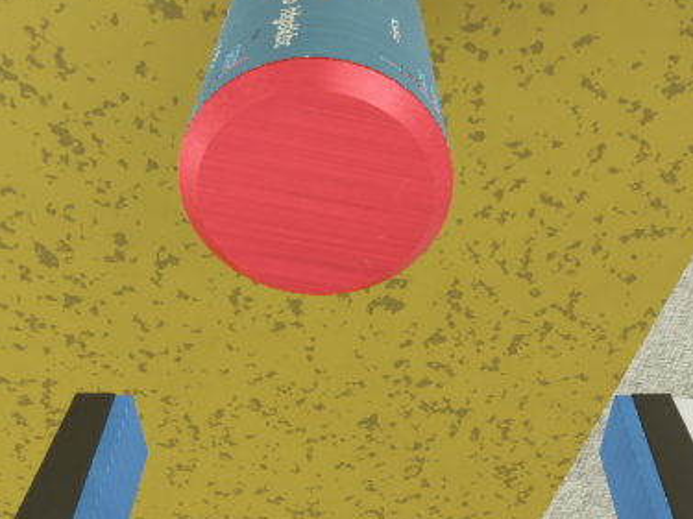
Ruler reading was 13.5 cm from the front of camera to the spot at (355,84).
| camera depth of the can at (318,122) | 13.8 cm |
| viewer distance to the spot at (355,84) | 13.5 cm |
